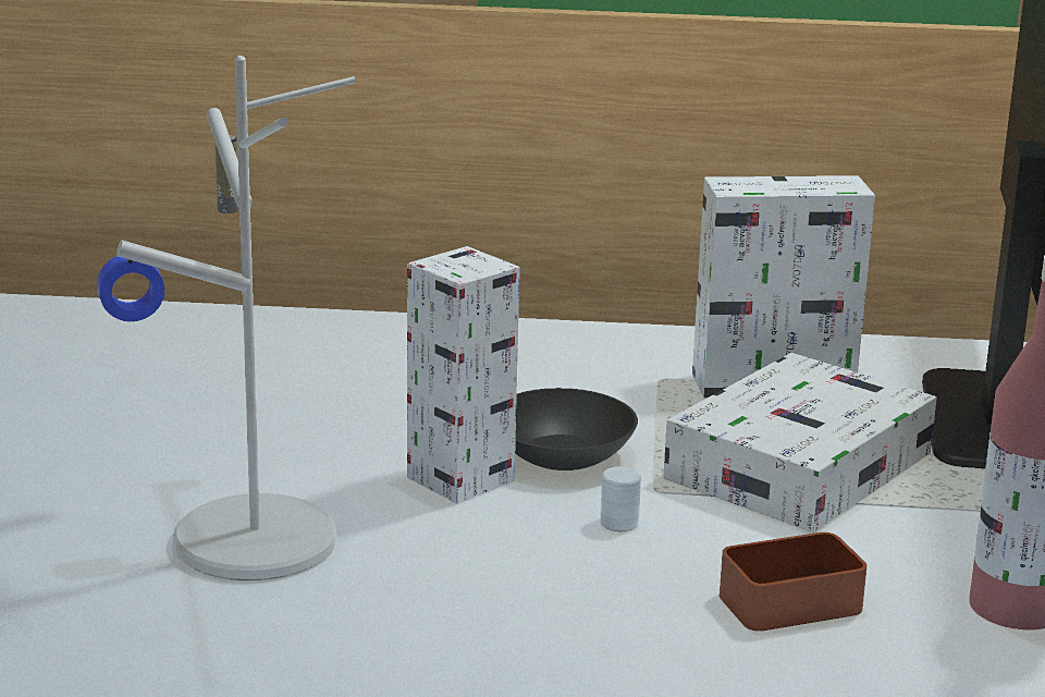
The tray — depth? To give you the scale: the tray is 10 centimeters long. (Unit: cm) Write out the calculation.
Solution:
True size ≈ 10.0 cm (as stated)
Endpoints: (720, 592), (865, 570)
Size in pixels = √((865 − 720)² + (592 − 570)²) = 147 px
Focal length ≈ 1960 px
Depth = focal length × true size / size in pixels = 1960 × 10.0 / 147 = 133.3 cm
